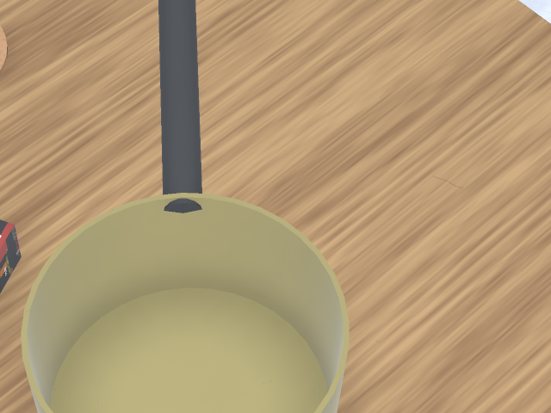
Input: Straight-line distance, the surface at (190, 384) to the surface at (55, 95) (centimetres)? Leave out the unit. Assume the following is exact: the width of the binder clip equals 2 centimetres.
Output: 23.3
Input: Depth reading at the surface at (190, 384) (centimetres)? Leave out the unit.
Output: 88.3
